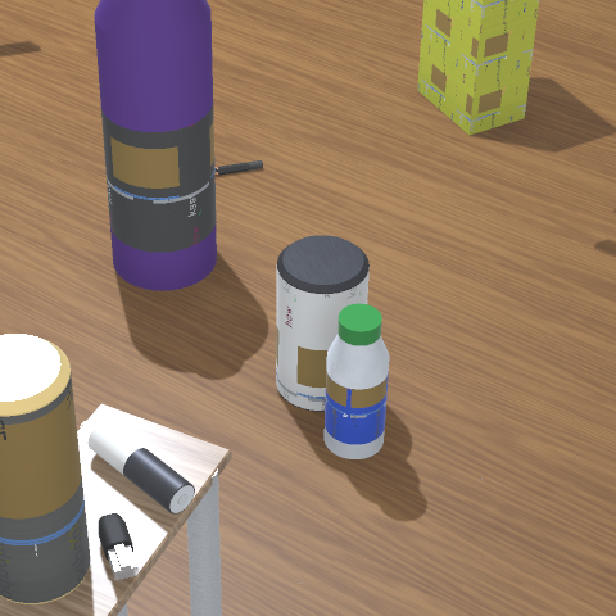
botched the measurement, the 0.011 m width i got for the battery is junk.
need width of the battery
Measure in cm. 1.8 cm.
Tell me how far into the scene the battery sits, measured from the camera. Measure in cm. 80.2 cm.
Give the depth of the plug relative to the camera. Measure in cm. 76.7 cm.
